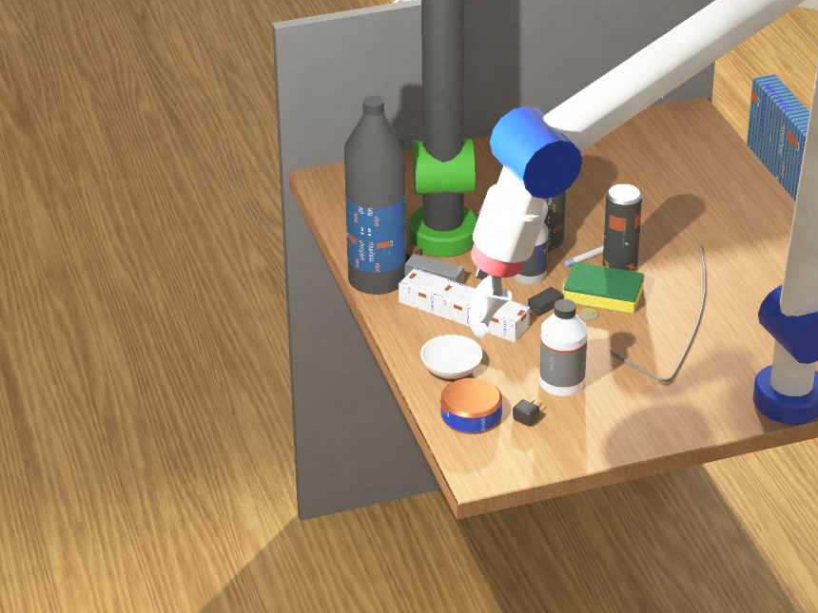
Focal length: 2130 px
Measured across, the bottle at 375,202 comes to 0.09 meters.
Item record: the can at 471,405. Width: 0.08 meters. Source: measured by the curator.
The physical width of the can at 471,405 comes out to 0.08 meters.
